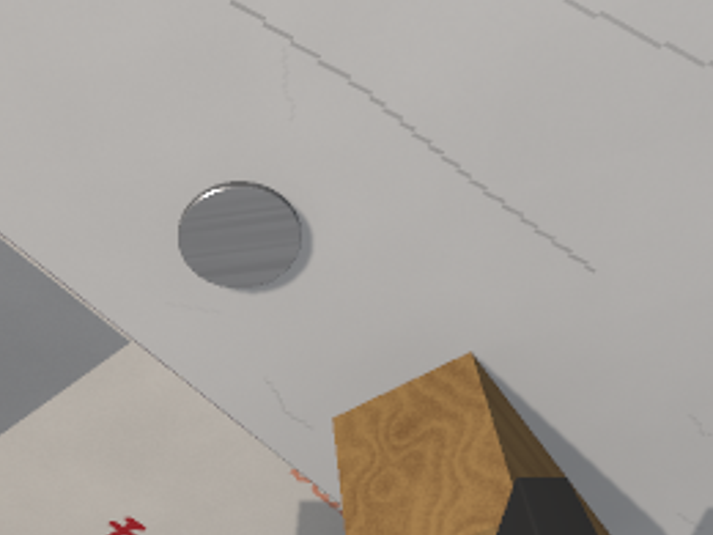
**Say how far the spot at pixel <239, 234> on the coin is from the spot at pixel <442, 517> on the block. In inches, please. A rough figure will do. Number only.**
2

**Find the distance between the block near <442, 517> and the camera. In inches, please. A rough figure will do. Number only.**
6

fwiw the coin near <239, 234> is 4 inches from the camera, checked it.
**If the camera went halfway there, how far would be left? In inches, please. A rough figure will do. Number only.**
2

